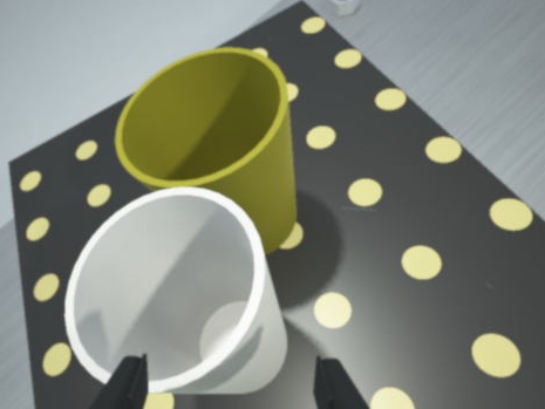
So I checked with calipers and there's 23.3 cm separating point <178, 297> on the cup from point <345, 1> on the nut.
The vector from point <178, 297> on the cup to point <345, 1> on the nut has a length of 23.3 cm.
